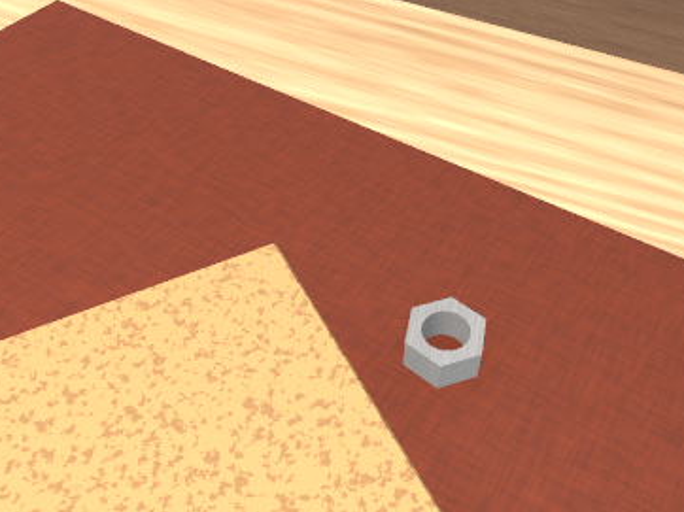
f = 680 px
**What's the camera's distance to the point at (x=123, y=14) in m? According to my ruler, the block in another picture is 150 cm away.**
0.392 metres

